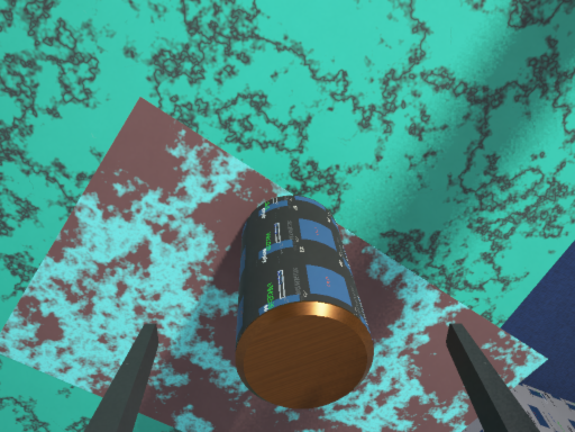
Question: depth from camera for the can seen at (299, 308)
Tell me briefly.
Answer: 217 mm.

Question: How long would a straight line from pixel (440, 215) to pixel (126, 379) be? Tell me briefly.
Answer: About 255 mm apart.

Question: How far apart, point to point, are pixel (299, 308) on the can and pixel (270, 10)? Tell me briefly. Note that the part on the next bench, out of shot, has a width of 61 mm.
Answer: Around 165 mm.

